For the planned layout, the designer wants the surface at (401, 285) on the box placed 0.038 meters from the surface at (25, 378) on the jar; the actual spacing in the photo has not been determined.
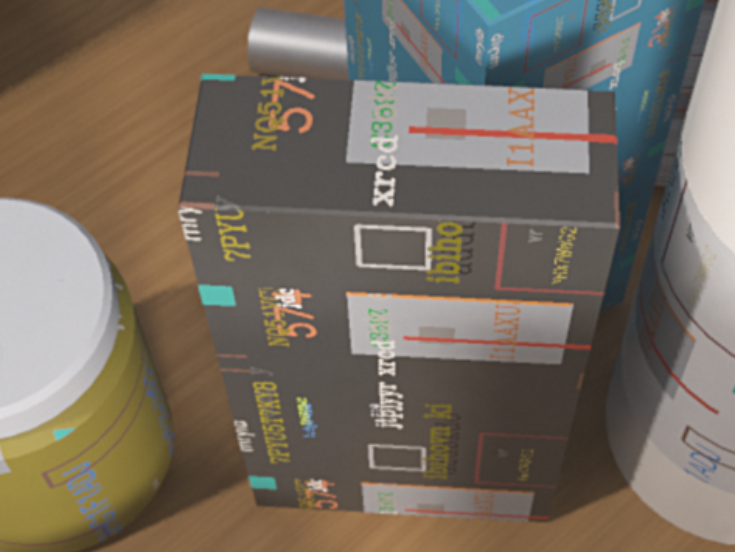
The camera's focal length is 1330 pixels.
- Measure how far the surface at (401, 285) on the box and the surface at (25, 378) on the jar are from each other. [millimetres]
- 113mm
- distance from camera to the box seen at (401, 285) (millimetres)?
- 320mm
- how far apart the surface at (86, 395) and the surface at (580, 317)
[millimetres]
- 144mm
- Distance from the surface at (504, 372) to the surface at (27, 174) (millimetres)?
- 251mm
